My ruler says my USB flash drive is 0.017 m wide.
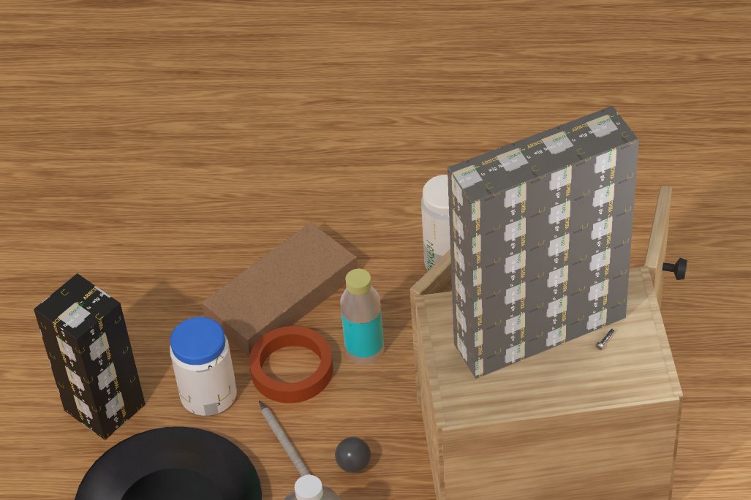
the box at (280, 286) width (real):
0.09 m.
